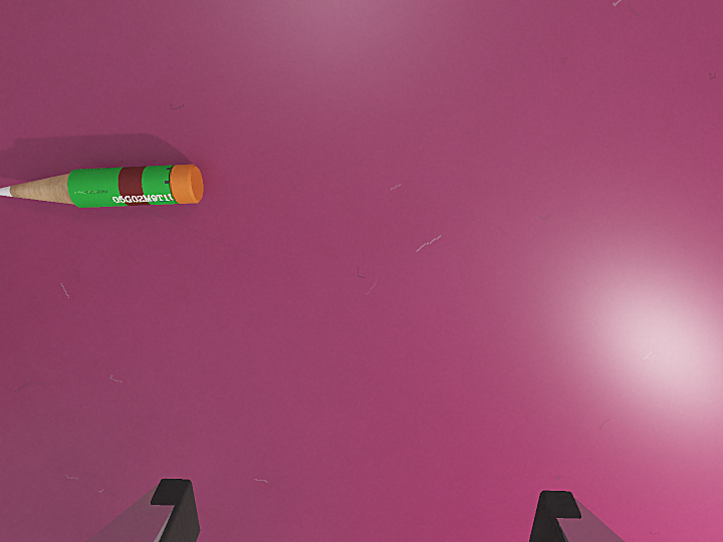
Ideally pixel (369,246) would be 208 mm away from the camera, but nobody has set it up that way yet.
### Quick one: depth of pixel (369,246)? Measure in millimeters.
243mm.

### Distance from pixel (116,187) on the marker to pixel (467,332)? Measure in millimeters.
184mm.

